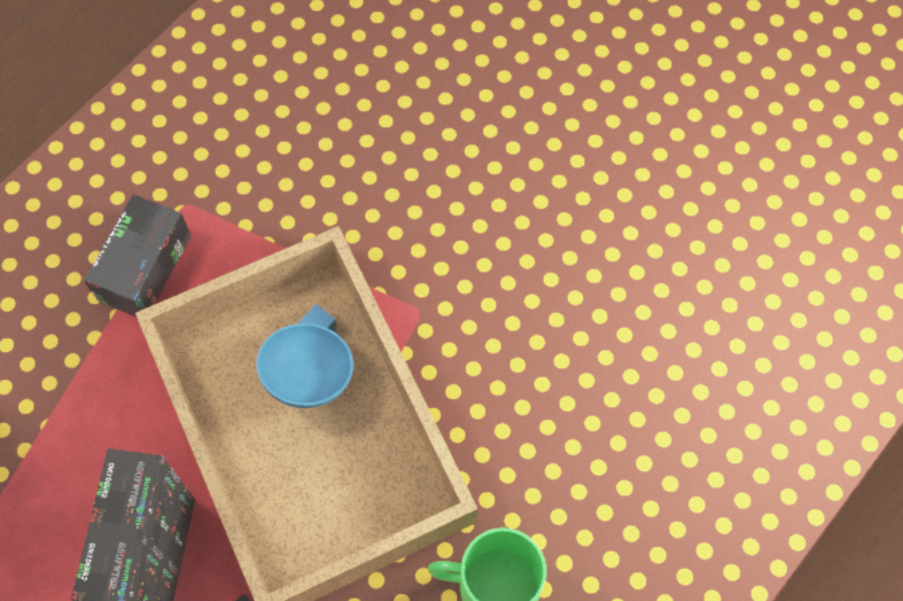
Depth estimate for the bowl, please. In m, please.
1.58 metres

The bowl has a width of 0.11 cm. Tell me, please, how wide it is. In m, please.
I think there's been a mix-up: it looks like 0.11 metres, not 0.11 cm.

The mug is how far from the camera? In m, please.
1.51 metres

